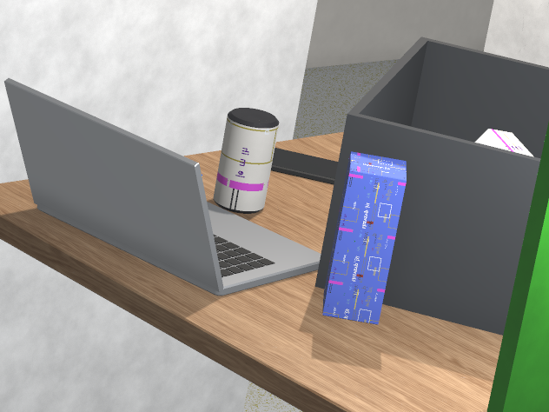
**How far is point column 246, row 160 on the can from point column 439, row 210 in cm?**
34cm

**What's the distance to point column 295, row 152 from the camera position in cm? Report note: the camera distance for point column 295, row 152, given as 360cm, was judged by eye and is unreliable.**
382cm

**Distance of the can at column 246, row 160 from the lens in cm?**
355cm

